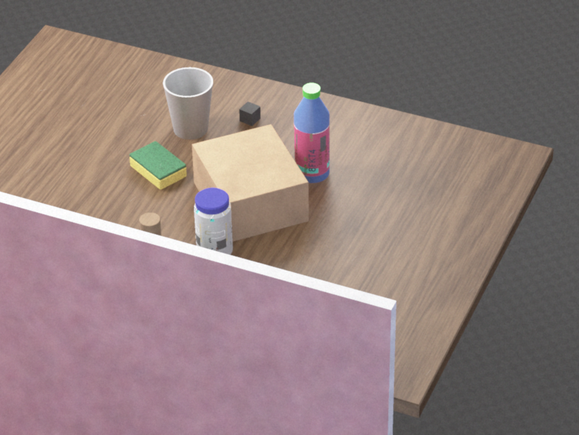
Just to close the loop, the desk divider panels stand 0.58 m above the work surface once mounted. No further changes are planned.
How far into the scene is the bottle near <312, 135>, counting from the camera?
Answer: 3.44 m
